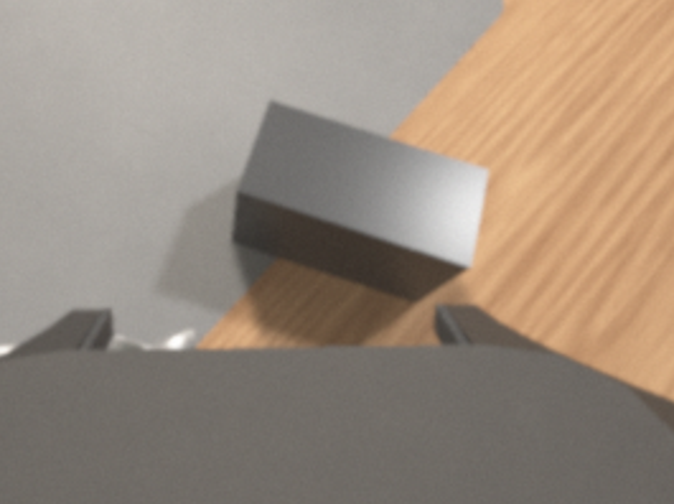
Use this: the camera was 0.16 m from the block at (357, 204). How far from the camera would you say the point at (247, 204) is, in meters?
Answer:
around 0.16 m
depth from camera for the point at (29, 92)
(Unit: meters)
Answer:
around 0.2 m
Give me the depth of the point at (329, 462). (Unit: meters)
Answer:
around 0.04 m
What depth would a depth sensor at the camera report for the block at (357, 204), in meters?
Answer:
0.16 m
